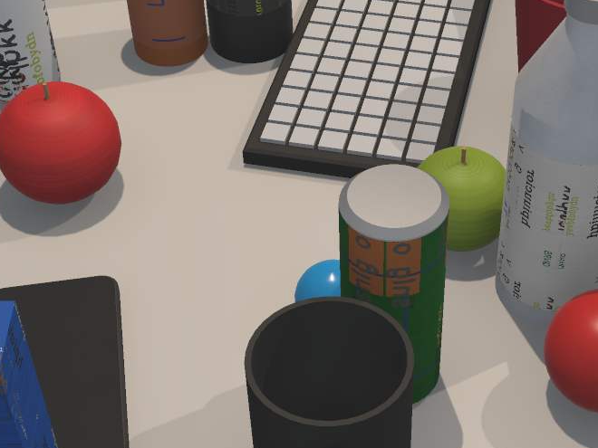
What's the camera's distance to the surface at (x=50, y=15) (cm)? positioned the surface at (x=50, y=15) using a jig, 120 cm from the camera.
120
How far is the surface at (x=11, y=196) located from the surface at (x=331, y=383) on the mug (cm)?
35
